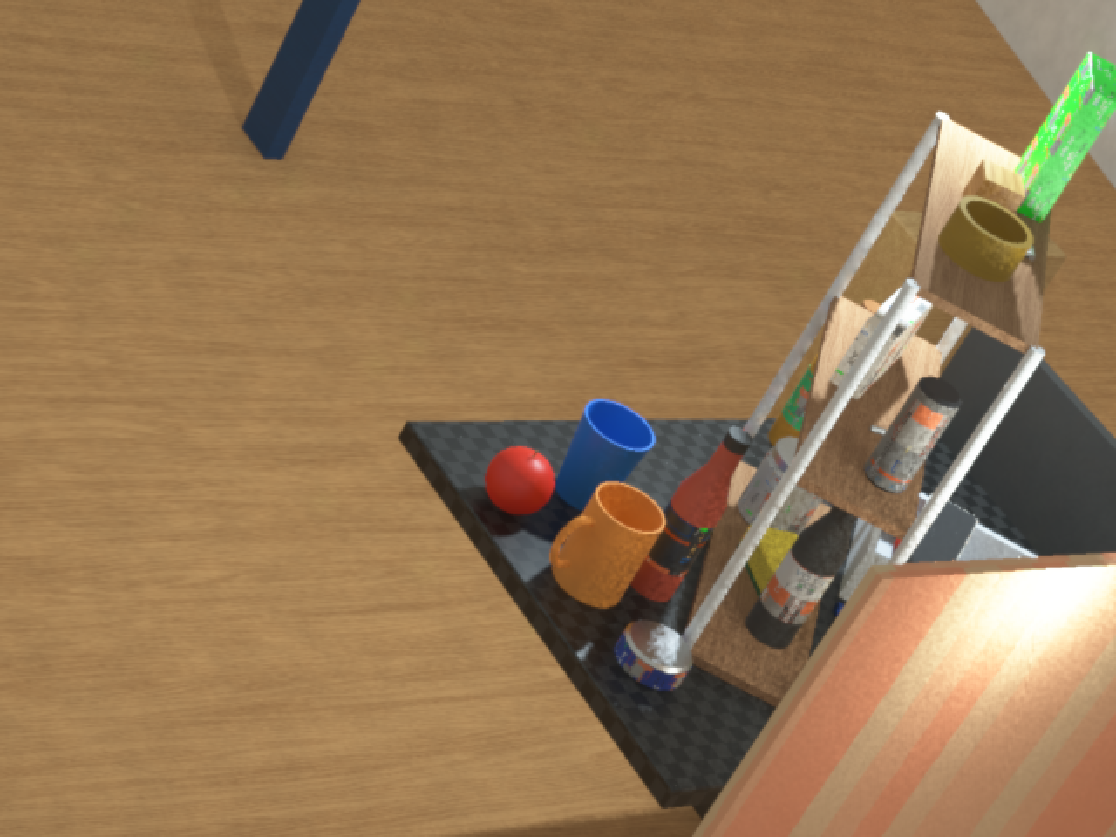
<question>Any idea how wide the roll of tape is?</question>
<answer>approx. 0.09 m</answer>
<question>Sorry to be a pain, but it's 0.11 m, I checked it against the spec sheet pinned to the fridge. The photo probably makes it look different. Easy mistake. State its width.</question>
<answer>0.11 m</answer>
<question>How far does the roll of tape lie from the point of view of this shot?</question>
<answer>approx. 4.19 m</answer>
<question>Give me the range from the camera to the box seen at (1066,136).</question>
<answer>approx. 4.38 m</answer>
